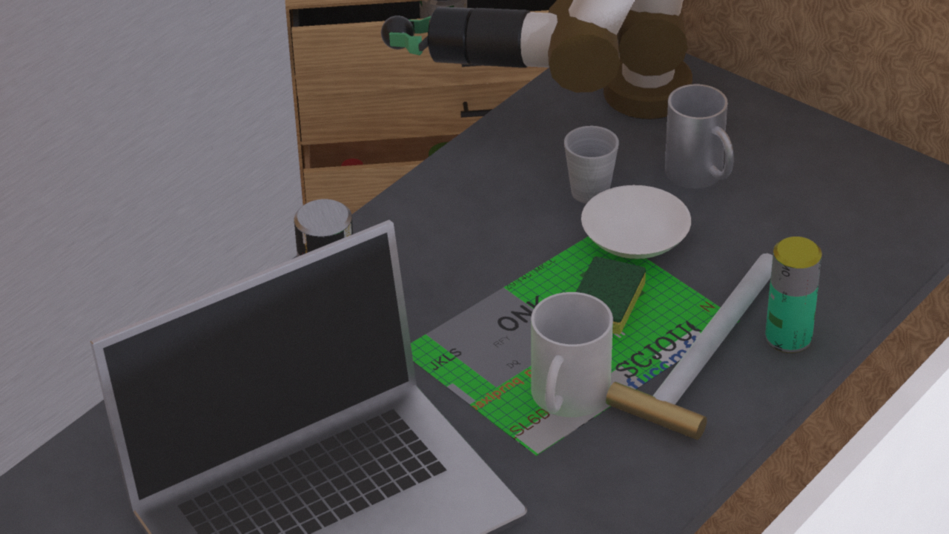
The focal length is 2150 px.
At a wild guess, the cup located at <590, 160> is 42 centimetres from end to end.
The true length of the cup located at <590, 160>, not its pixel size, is 8 centimetres.
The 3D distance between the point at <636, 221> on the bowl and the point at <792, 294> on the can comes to 30 centimetres.
